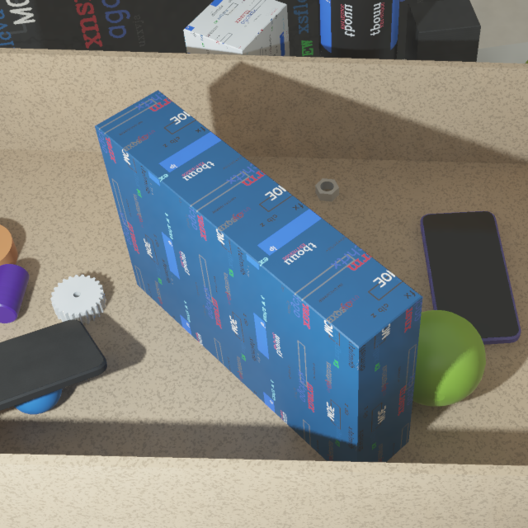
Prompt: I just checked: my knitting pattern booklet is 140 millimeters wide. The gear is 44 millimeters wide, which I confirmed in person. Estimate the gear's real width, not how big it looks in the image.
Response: 44 millimeters

